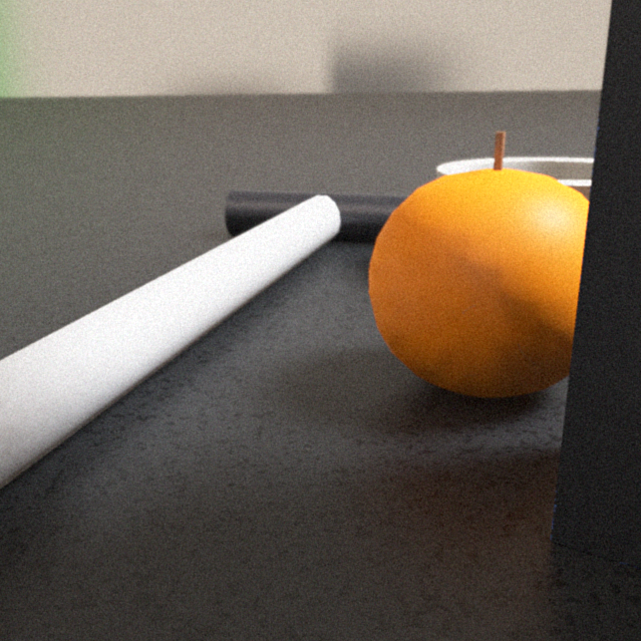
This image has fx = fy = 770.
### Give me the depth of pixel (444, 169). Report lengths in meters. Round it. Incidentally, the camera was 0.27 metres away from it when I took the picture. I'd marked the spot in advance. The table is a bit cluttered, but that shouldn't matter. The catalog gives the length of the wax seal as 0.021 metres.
The depth is 0.27 metres.

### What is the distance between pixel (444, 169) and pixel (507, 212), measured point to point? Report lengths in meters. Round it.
It comes to 0.12 metres.

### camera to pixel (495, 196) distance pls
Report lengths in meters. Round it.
0.15 metres from the camera.

